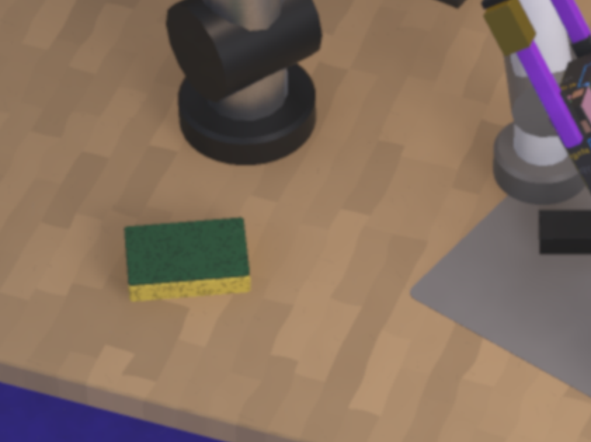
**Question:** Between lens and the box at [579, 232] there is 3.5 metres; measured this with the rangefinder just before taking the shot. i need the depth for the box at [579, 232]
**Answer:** 3.5 metres

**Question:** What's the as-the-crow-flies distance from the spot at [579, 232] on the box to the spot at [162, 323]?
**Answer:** Roughly 0.45 metres

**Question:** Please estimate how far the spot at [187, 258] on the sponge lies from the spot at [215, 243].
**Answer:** Roughly 0.04 metres

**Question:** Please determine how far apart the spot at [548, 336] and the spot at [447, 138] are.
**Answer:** Roughly 0.31 metres

